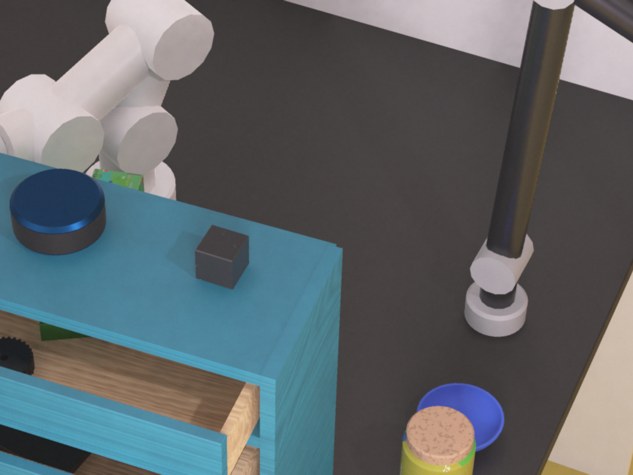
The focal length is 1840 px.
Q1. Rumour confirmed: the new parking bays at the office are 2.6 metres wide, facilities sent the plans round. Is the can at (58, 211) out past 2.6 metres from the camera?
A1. no

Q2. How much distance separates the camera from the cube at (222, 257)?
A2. about 1.6 metres

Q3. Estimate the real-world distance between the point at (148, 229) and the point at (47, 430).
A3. about 0.2 metres

